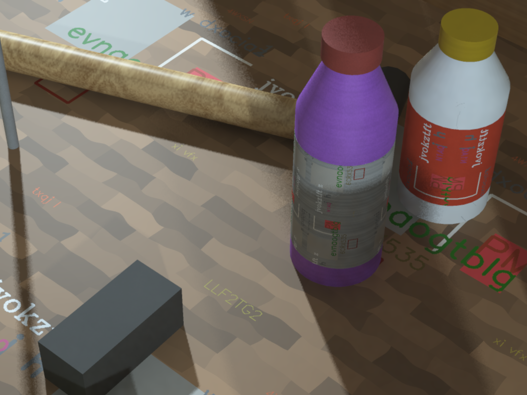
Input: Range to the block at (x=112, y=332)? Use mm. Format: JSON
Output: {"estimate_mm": 588}
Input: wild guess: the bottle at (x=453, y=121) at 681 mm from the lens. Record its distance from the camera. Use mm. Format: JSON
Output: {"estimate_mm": 631}
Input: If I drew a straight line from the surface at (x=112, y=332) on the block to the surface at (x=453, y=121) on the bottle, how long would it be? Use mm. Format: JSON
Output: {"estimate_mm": 213}
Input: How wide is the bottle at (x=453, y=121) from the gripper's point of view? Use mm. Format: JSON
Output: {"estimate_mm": 53}
